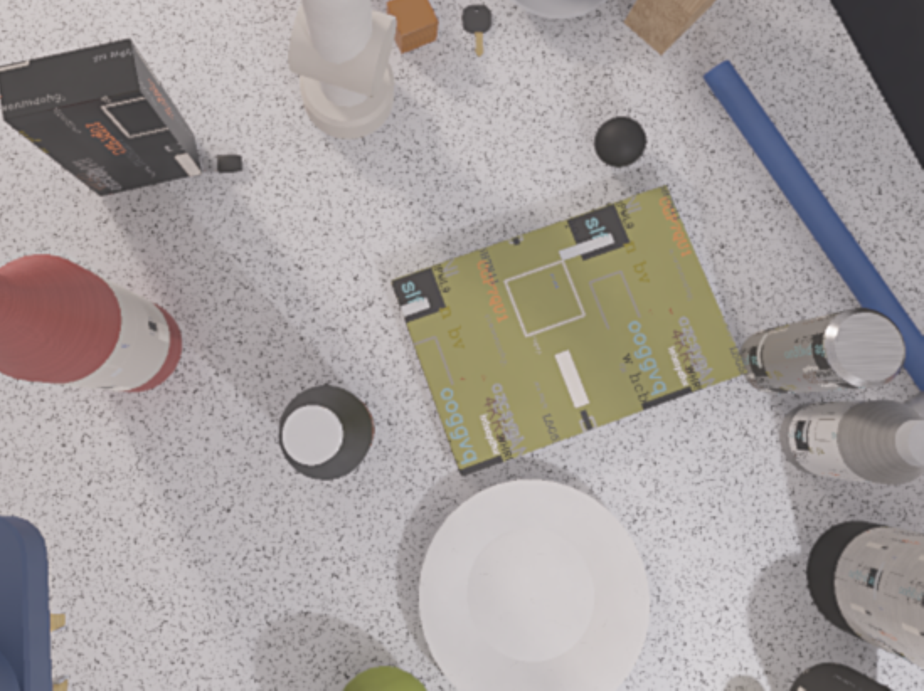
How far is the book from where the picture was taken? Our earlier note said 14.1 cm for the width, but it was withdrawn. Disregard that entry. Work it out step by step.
Real size ≈ 16.5 cm
Edge pixels: (533, 231), (603, 424)
Size in pixels = √((603 - 533)² + (424 - 231)²) = 205 px
Focal length ≈ 770 px
Distance = focal length × real size / size in pixels = 770 × 16.5 / 205 = 62.0 cm
